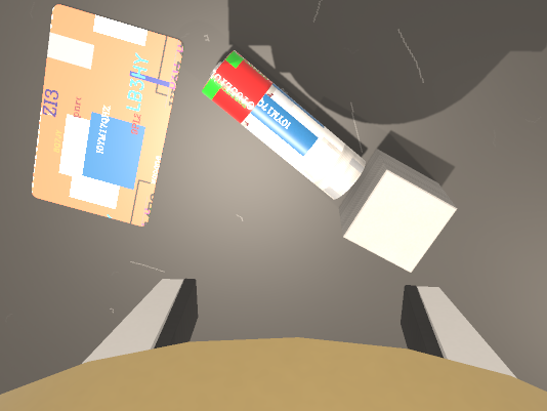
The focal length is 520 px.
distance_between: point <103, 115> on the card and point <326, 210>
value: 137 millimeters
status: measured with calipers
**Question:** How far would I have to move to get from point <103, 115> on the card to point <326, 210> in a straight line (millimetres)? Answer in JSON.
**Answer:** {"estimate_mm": 137}

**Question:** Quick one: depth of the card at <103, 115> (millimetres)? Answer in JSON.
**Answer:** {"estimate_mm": 294}

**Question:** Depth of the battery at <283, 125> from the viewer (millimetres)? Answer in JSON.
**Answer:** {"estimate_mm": 263}

